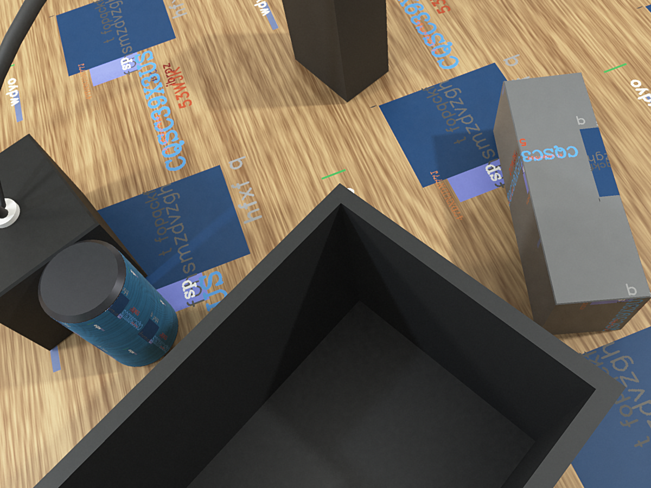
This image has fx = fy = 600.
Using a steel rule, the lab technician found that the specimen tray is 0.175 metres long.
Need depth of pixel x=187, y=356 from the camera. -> I'd estimate 0.347 metres.
